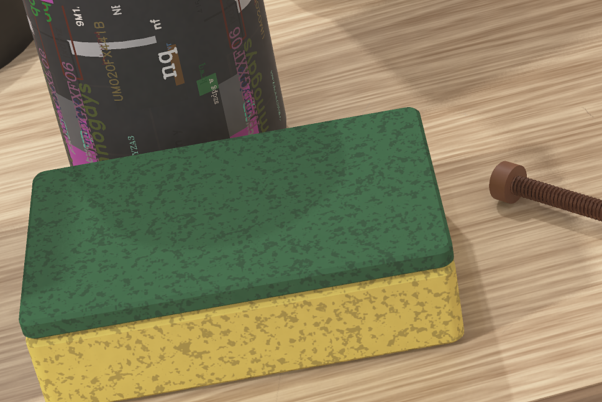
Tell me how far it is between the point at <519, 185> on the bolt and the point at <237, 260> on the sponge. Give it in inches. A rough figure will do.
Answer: 4in.
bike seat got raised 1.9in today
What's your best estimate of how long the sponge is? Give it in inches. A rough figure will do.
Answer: 4in.
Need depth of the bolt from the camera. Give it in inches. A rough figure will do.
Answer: 19in.
